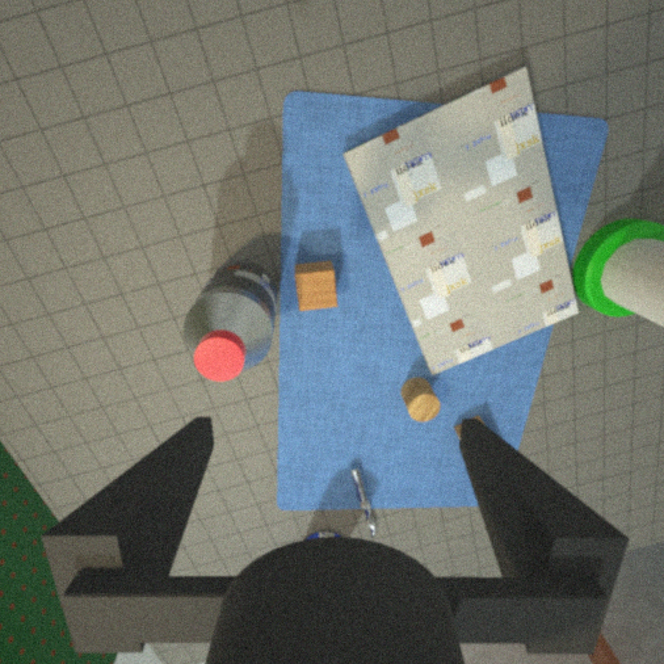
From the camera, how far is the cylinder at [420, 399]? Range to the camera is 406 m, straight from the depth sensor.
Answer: I think there's been a mix-up: it looks like 406 millimeters, not 406 m.
